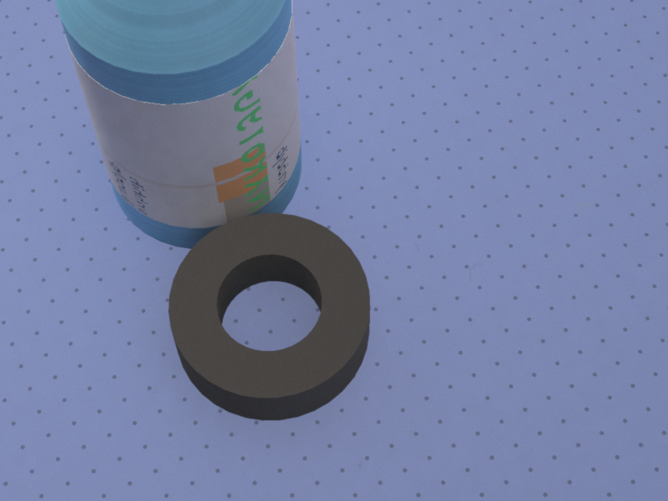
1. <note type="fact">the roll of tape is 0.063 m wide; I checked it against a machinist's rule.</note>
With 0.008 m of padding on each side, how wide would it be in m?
0.079
